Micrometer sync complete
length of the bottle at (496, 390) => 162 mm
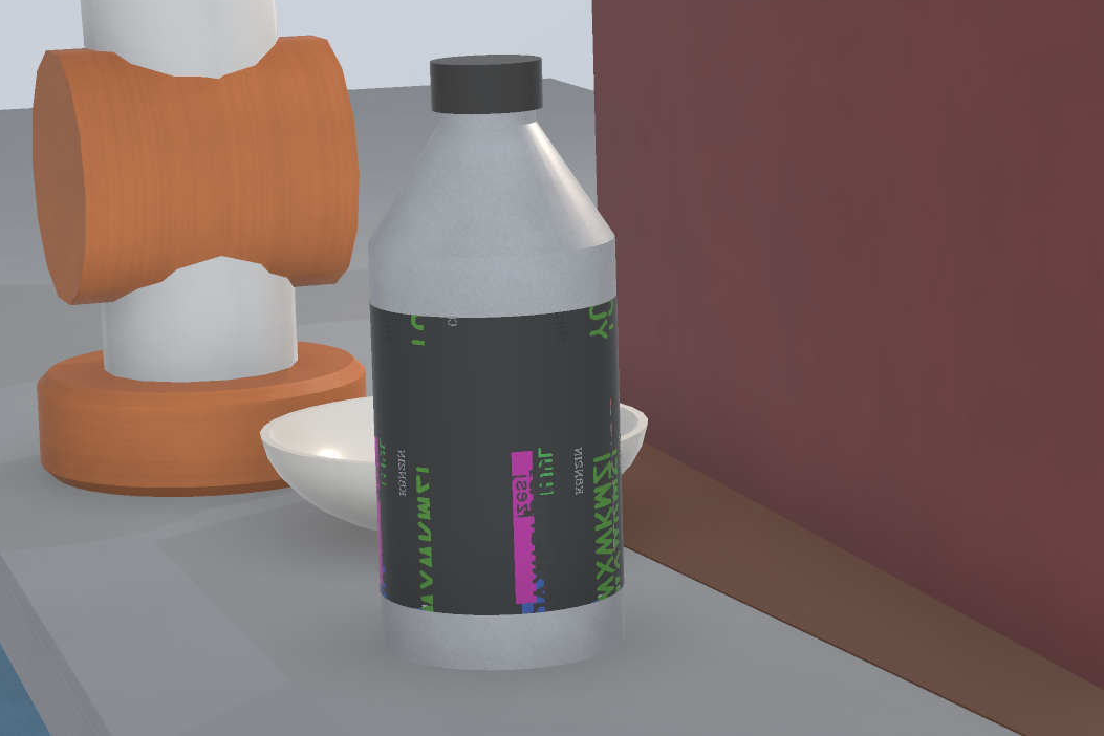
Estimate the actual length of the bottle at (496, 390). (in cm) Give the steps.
Physical size = 16.2 cm, as given
There's nothing to calculate: the length is 16.2 cm.
